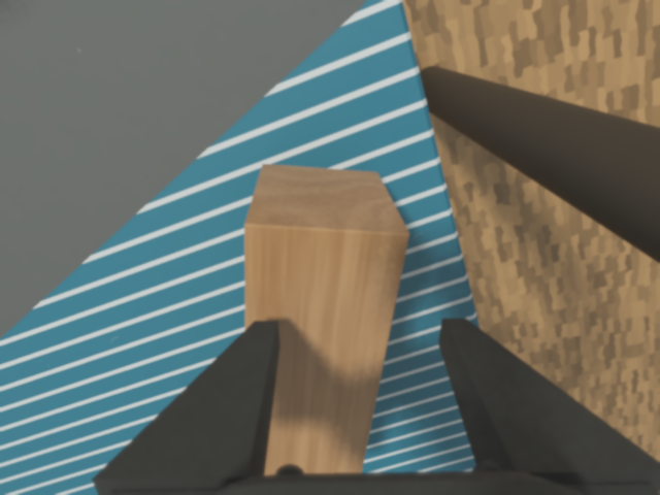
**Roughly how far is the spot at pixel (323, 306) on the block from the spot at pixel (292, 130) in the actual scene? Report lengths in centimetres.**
7.8 cm

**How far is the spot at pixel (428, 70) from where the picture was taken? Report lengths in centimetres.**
87.4 cm

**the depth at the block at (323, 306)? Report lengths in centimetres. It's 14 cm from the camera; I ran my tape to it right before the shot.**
14 cm

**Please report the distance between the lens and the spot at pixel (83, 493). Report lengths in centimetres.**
27.8 cm

